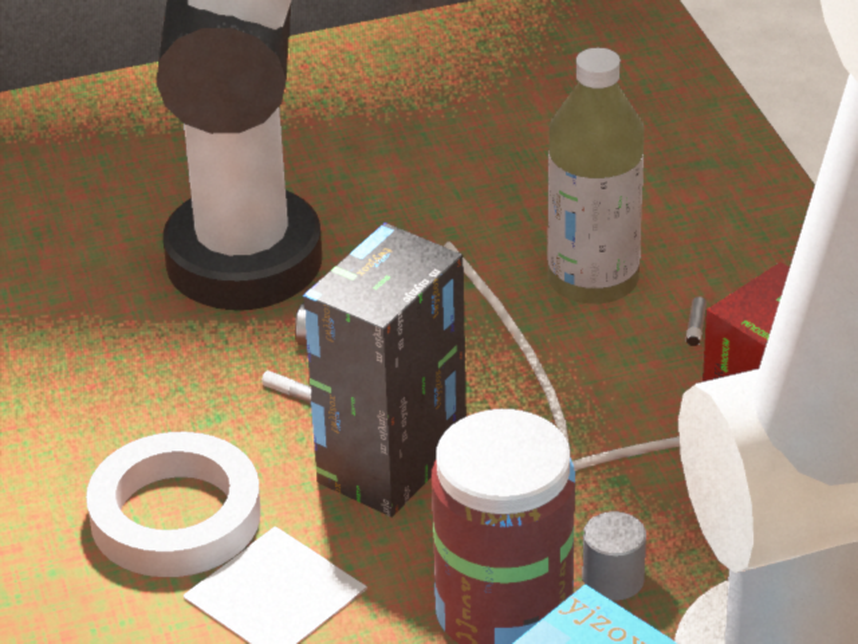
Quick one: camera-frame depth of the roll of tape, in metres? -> 1.65
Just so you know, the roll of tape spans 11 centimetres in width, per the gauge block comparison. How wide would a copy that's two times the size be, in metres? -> 0.22
